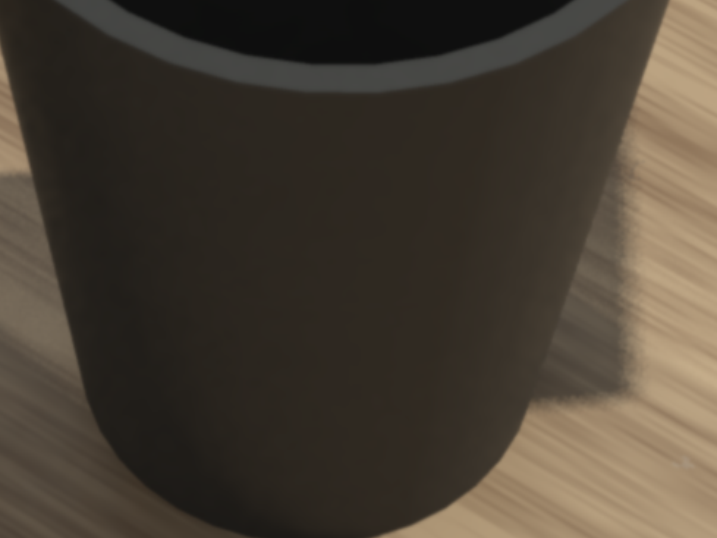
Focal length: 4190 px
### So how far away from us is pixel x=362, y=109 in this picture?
The camera is 14.4 inches from pixel x=362, y=109.

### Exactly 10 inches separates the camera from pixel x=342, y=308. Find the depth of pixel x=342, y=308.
10 inches, as you mentioned.

